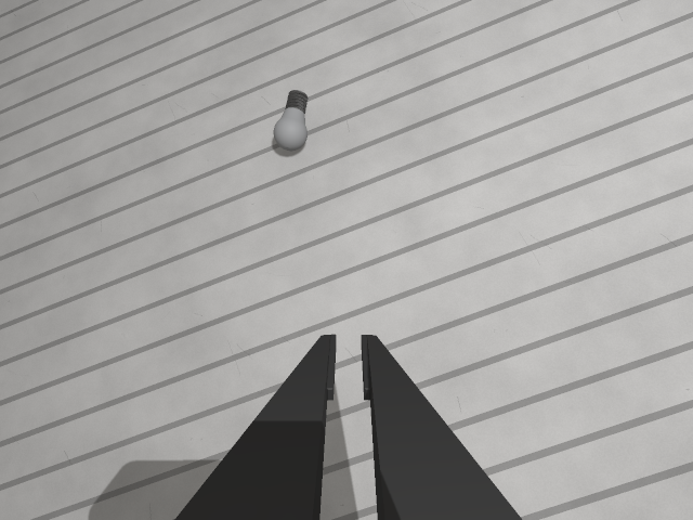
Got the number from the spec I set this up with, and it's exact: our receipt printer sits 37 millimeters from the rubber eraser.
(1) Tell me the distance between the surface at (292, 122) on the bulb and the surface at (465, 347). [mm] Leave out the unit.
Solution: 174
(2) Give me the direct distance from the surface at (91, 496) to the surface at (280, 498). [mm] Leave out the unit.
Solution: 237
